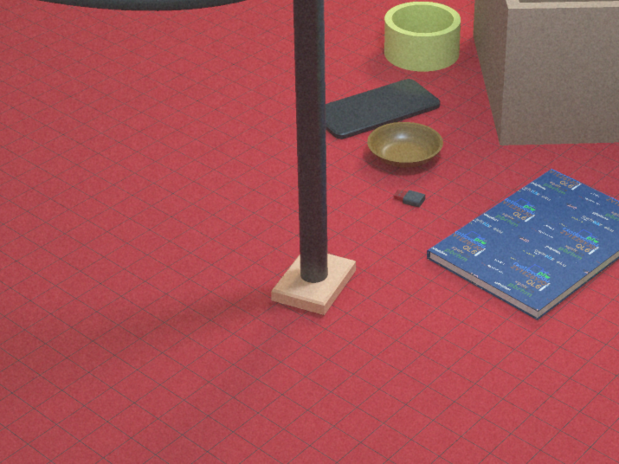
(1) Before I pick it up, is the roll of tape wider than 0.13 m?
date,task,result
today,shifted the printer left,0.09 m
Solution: no
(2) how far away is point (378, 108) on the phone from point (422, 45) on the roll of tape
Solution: 0.12 m
